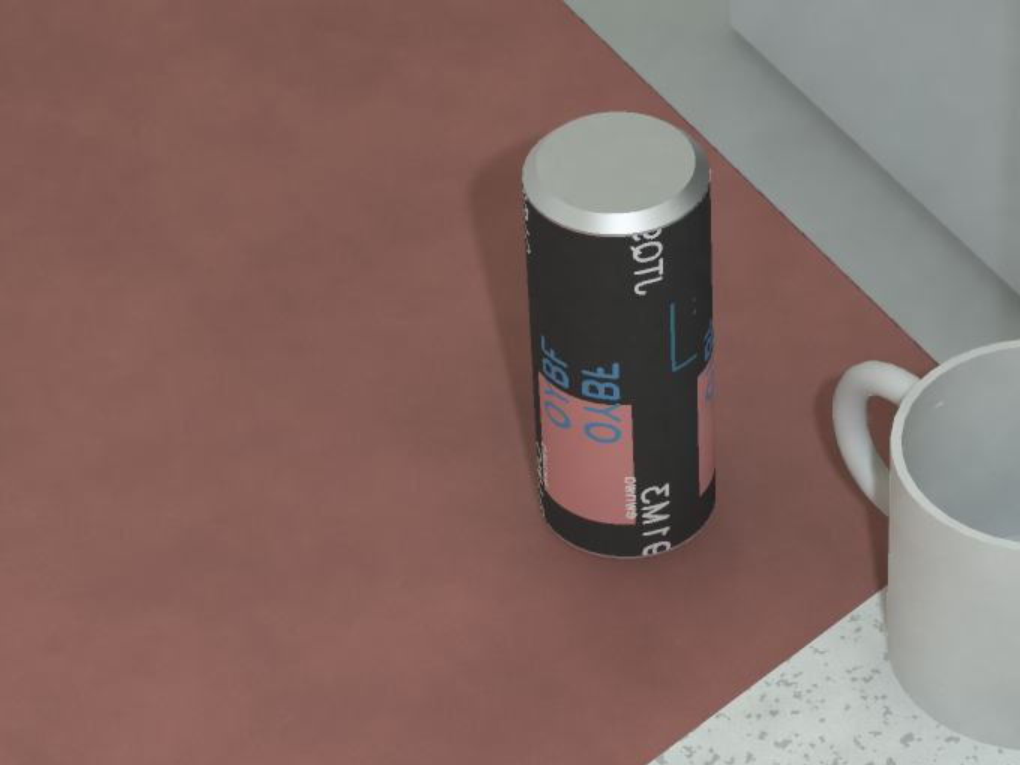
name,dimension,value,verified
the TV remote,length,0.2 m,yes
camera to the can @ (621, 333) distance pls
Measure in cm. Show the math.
True size ~ 5.2 cm
Edges: (531, 337), (711, 334)
Apparent size = sqrt((711 - 531)**2 + (337 - 334)**2) = 180 px
Focal length ~ 4700 px
Depth = focal length * true size / apparent size = 4700 * 5.2 / 180 = 135.8 cm
